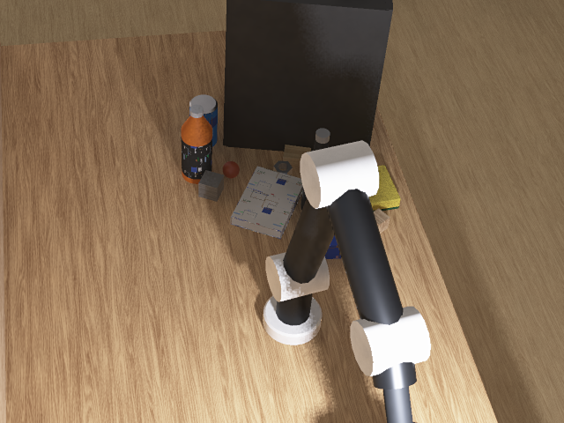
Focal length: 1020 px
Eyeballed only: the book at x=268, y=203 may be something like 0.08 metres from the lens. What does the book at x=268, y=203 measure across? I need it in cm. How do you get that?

Distance from the camera ≈ 230.1 cm
Endpoints: (244, 191), (291, 213)
Apparent size = sqrt((291 - 244)^2 + (213 - 191)^2) = 52 px
True size = distance from the camera * apparent size / focal length = 230.1 * 52 / 1020 = 11.7 cm
